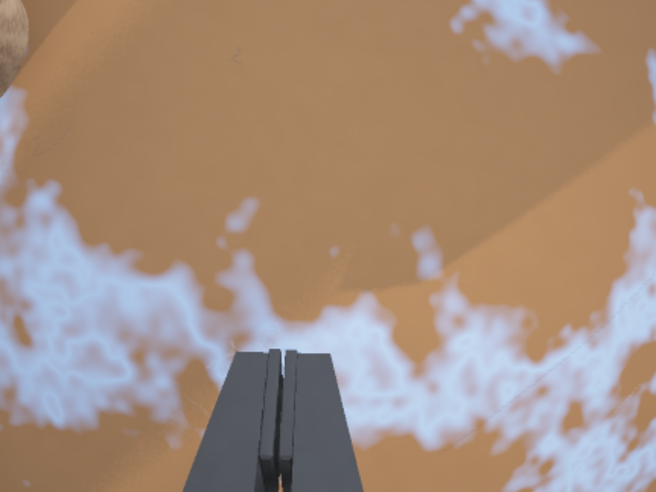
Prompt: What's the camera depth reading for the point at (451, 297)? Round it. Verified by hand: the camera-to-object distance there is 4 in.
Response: 4 in

